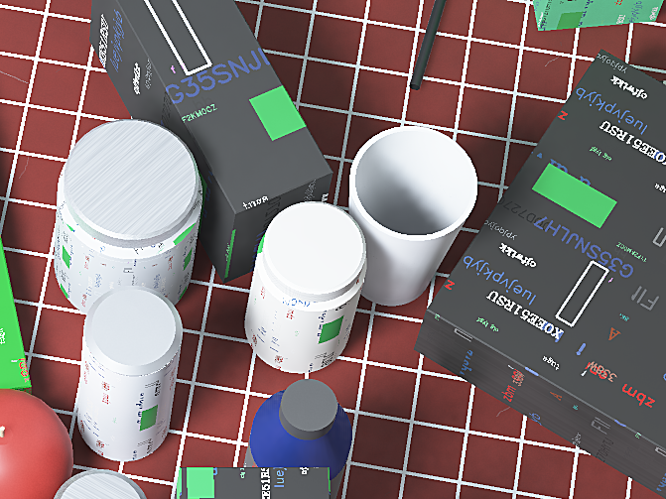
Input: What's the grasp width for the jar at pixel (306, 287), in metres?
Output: Probably around 0.06 m.
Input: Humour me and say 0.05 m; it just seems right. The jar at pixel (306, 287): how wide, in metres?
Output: About 0.06 m.
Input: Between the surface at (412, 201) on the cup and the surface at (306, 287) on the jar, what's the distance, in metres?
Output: Just about 0.14 m.
